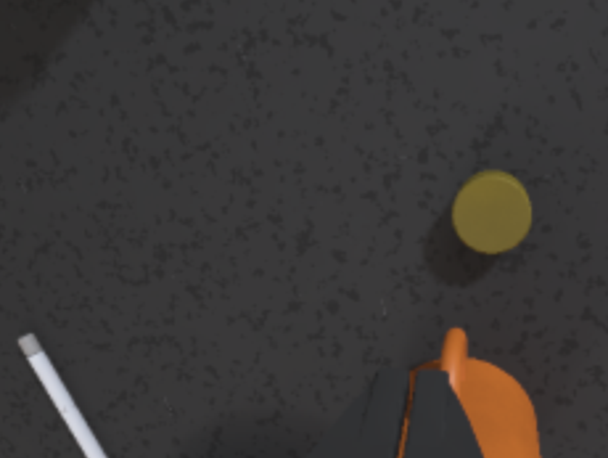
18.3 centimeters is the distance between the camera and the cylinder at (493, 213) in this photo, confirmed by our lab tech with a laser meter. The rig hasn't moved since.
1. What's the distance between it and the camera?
18.3 centimeters
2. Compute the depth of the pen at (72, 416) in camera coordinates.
28.3 centimeters
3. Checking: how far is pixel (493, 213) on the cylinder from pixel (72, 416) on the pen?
21.4 centimeters
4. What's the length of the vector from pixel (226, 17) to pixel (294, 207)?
7.5 centimeters
